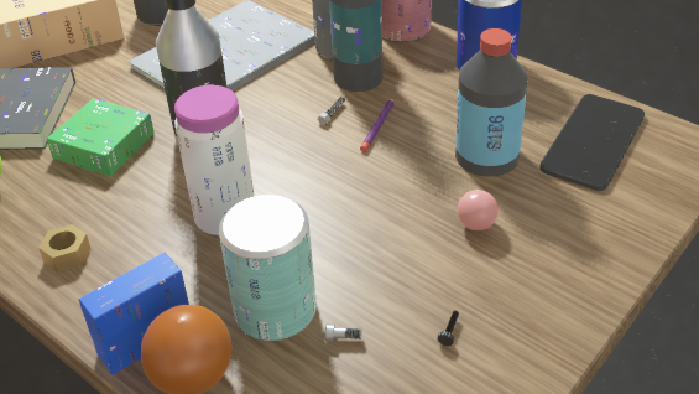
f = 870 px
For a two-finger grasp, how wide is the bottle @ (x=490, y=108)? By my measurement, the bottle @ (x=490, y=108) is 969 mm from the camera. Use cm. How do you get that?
Depth ≈ 96.9 cm, as given
Edge pixels: (458, 100), (523, 105)
Span in pixels = √((523 − 458)² + (105 − 100)²) = 65 px
True span = depth × span in pixels / focal length = 96.9 × 65 / 870 = 7.2 cm
